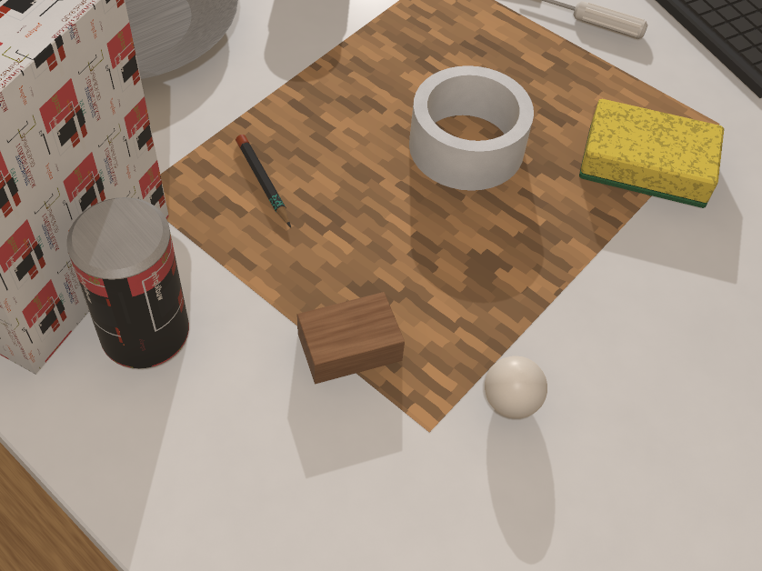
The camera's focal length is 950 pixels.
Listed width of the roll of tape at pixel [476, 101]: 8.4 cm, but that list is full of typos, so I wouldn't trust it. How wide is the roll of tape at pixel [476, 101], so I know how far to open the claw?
around 9.4 cm
